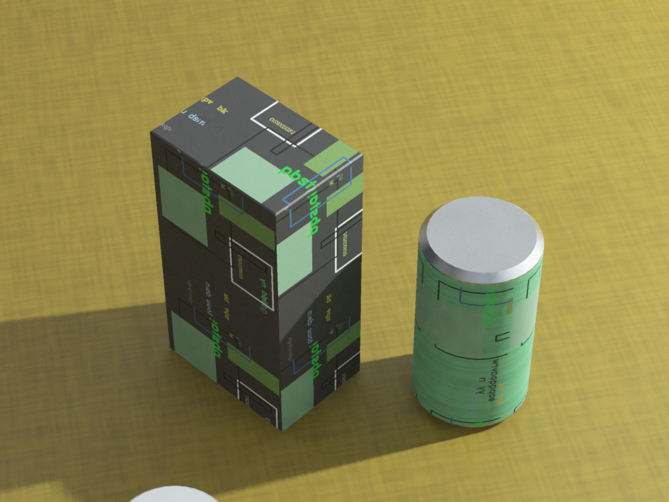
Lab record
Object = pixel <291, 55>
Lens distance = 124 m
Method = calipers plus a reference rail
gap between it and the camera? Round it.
Roughly 124 cm. The 124 m figure must have the wrong number or unit.

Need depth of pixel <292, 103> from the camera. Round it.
About 121 cm.

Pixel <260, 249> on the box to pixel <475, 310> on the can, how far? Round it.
About 12 cm.

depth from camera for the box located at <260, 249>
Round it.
About 91 cm.

